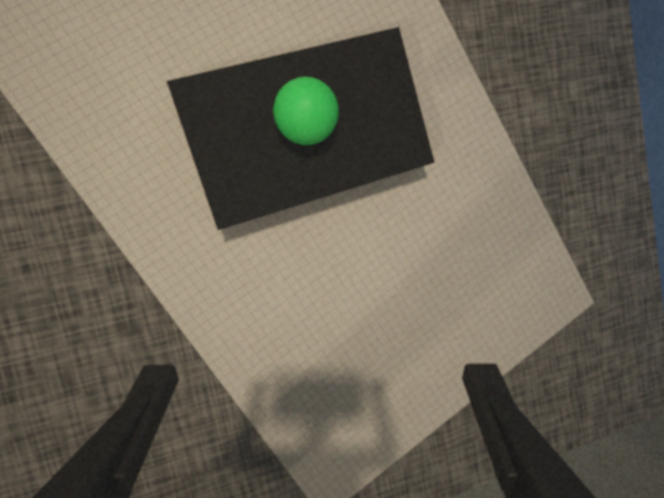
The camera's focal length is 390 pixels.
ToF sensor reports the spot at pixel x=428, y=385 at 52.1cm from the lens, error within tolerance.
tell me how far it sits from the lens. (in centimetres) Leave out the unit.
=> 52.1
